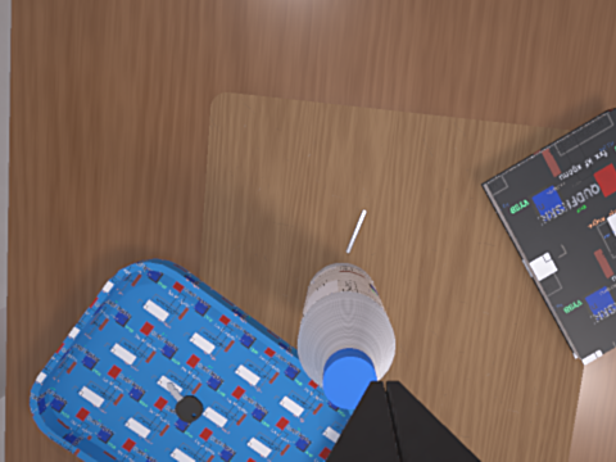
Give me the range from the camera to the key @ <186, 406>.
439 mm
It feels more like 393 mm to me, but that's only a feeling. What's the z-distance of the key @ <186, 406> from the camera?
439 mm
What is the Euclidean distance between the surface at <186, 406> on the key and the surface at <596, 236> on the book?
412 mm
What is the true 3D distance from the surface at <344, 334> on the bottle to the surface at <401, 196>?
181 mm
